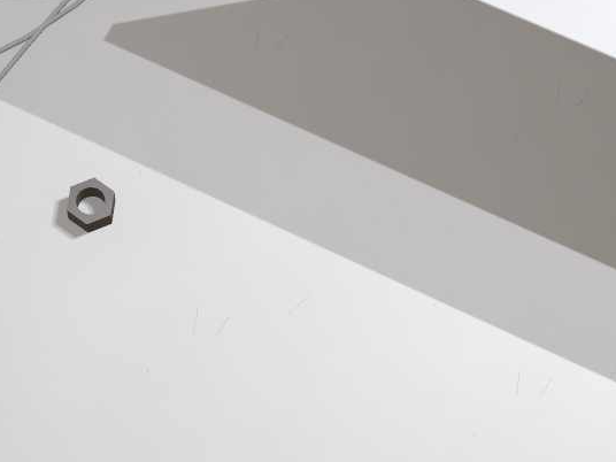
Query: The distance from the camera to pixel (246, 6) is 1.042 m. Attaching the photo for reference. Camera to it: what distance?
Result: 1.042 m
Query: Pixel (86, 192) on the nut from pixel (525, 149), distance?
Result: Around 0.261 m
